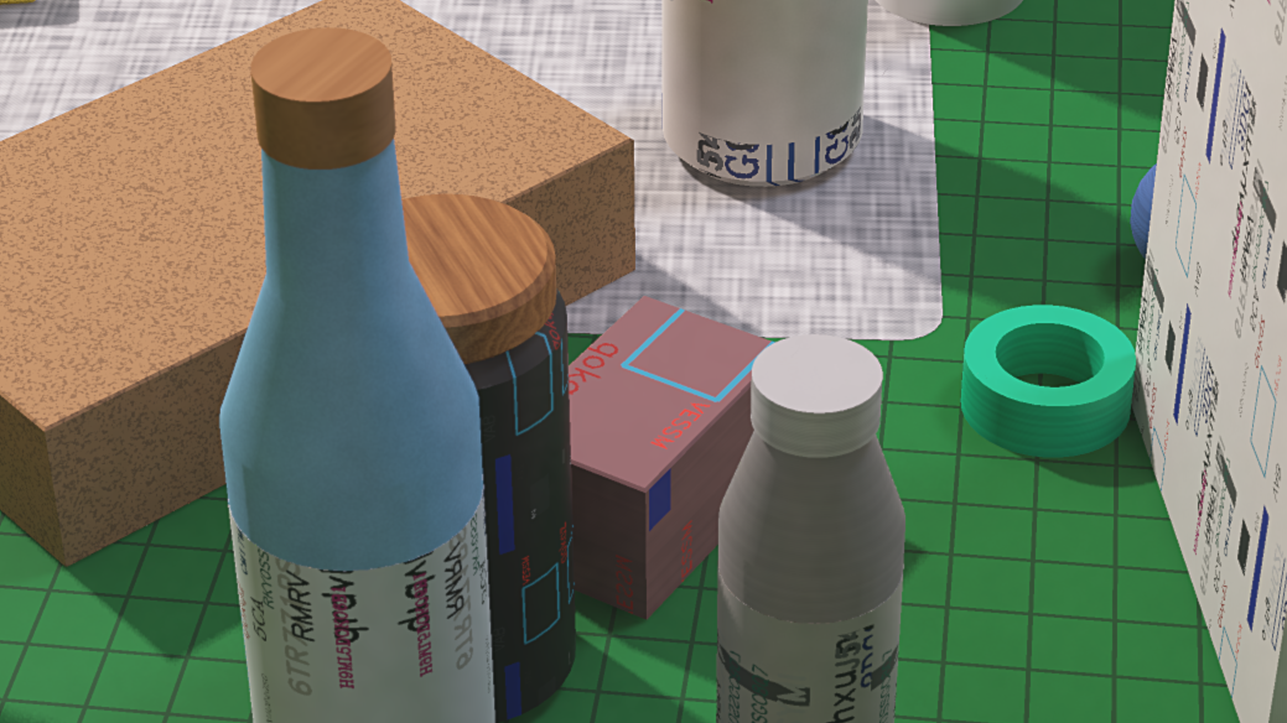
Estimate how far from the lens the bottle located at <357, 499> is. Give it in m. 0.697 m
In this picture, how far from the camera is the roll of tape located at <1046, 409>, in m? 0.905 m
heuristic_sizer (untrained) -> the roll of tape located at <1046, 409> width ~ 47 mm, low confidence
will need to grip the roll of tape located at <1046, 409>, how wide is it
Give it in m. 0.049 m
